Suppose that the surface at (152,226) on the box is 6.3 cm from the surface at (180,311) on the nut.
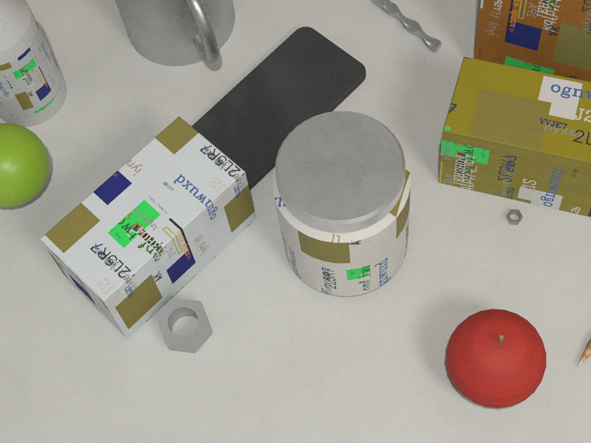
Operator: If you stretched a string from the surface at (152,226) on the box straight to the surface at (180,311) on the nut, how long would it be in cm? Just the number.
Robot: 6.3
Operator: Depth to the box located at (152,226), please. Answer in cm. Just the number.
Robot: 61.2
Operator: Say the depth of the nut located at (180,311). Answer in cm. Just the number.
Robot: 64.5
